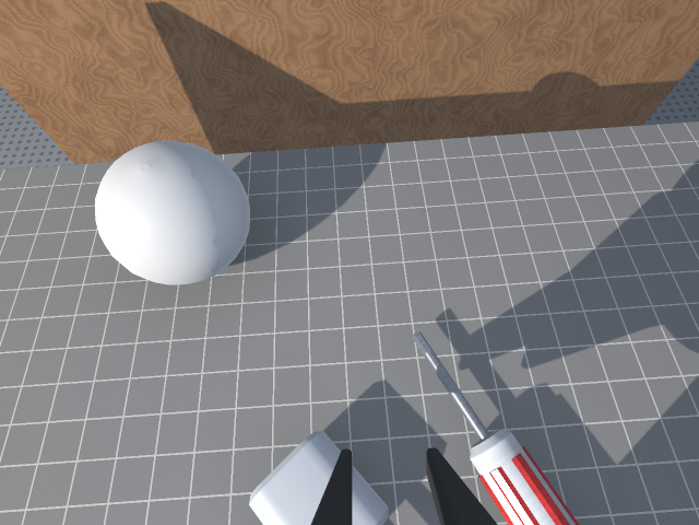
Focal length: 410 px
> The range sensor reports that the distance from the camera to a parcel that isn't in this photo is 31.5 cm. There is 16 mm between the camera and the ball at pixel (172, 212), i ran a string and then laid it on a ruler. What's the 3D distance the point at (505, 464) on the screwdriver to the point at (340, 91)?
Straight line: 57 cm.
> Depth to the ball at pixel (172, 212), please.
That 16 mm doesn't fit this picture. I'd estimate 16.5 cm.
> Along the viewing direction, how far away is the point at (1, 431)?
18.6 cm, roughly.
